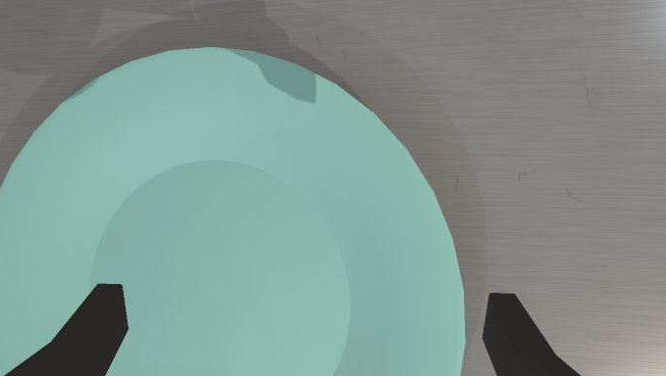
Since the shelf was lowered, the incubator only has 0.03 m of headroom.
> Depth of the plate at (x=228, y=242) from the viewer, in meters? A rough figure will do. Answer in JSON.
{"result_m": 0.28}
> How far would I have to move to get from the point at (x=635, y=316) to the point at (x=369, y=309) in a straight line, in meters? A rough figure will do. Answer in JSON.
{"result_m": 0.11}
